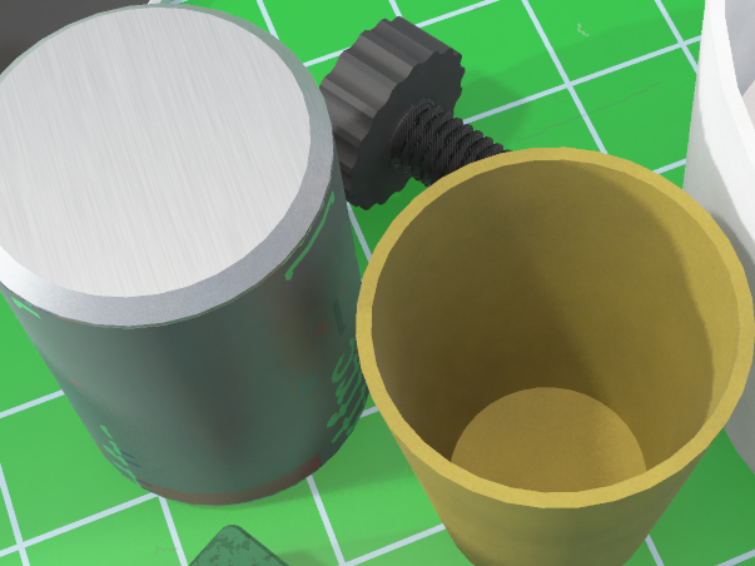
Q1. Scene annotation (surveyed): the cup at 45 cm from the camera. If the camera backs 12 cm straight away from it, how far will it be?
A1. 57 cm

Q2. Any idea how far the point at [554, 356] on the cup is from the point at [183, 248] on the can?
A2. roughly 13.3 cm

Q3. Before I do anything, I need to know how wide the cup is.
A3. roughly 8.6 cm

